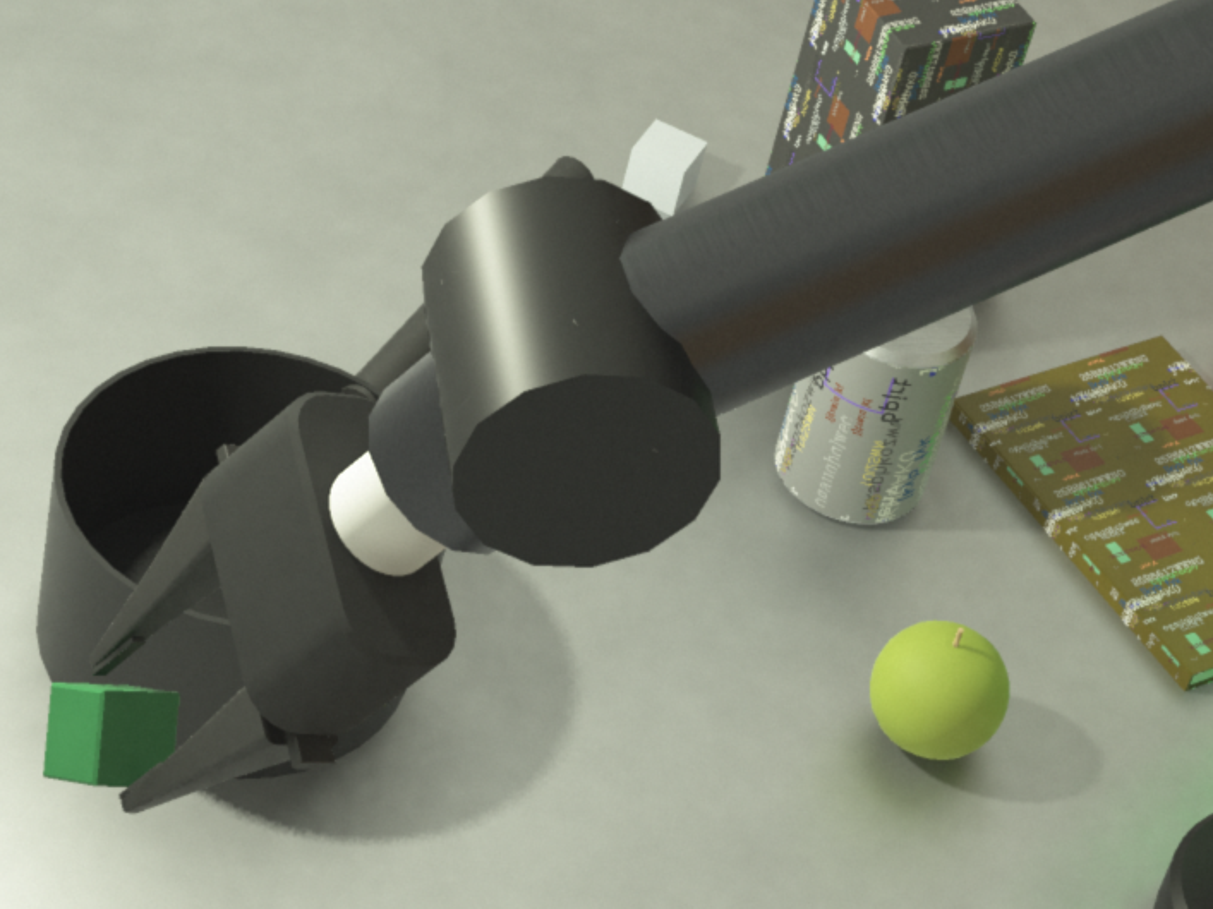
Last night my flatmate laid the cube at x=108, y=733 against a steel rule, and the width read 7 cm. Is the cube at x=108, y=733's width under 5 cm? no
